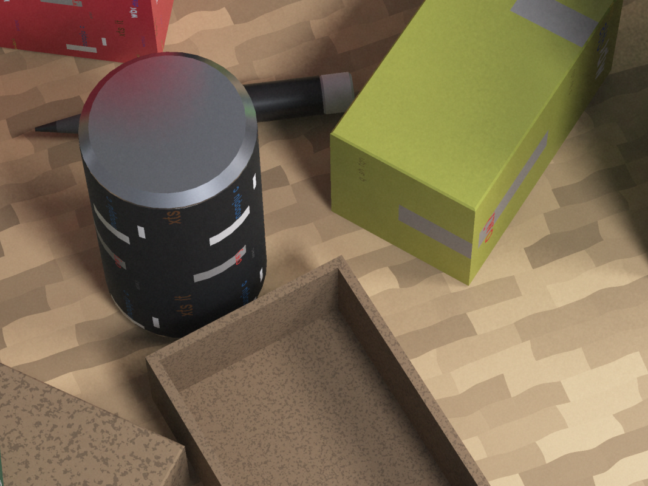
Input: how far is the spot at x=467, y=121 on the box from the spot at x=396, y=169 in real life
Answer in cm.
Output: 3.5 centimeters or so.
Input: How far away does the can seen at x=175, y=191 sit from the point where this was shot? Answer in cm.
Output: Around 94.6 centimeters.
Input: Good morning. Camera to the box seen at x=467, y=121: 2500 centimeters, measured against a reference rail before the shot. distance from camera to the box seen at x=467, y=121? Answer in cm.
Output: About 102 centimeters, going by the photo. Is 2500 centimeters a typo?
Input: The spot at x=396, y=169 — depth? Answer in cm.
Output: Approximately 101.2 centimeters.
